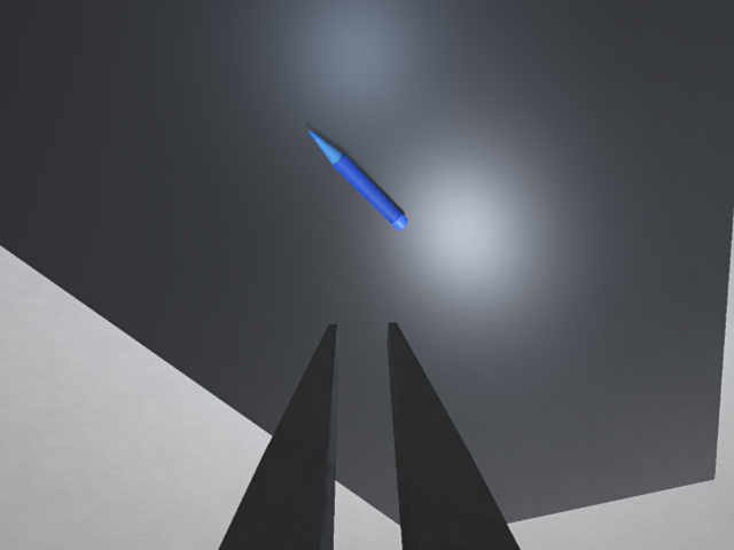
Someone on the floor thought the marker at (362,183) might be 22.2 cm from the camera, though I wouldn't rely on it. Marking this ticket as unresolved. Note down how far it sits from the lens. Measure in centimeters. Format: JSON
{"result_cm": 29.2}
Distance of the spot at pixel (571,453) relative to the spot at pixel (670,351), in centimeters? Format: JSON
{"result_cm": 25.5}
